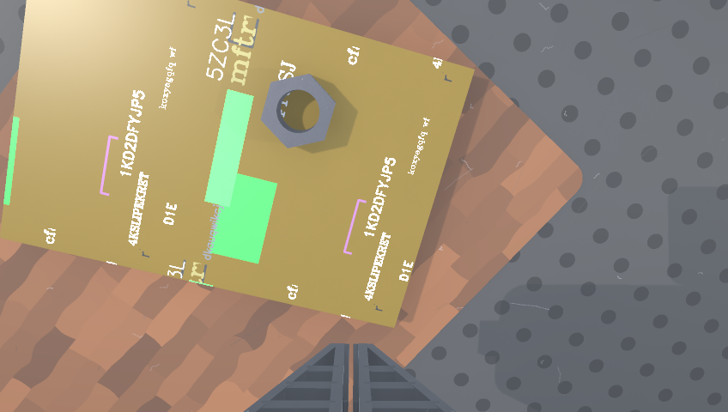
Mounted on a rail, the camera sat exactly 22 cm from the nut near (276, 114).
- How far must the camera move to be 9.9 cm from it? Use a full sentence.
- That comes to 12.1 cm.
